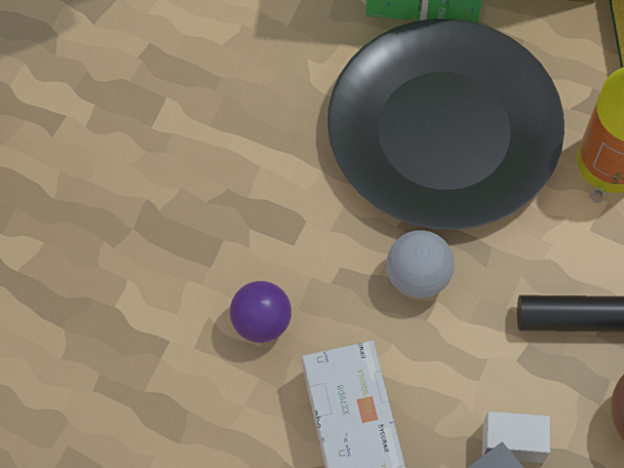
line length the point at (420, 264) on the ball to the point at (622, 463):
190 mm
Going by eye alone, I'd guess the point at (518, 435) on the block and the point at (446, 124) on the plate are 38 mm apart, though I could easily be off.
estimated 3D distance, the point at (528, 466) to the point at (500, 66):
300 mm
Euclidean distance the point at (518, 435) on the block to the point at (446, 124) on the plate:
246 mm
